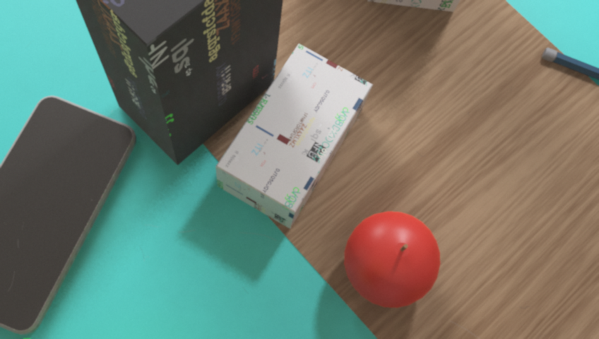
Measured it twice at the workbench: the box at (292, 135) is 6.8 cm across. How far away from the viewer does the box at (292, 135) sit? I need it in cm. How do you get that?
Actual span = 6.8 cm (as stated)
Edges: (254, 110), (332, 158)
Apparent span = √((332 - 254)² + (158 - 110)²) = 92 px
Focal length ≈ 650 px
Distance from the camera = focal length · actual span / apparent span = 650 · 6.8 / 92 = 48.0 cm
